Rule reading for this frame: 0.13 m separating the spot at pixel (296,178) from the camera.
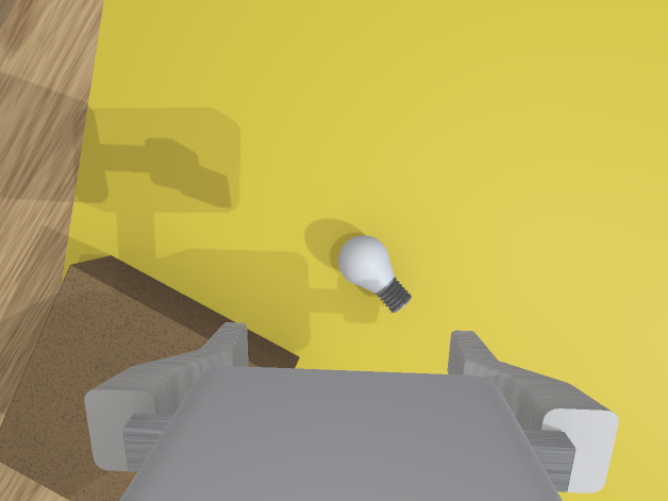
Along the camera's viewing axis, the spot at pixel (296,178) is 0.13 m out.
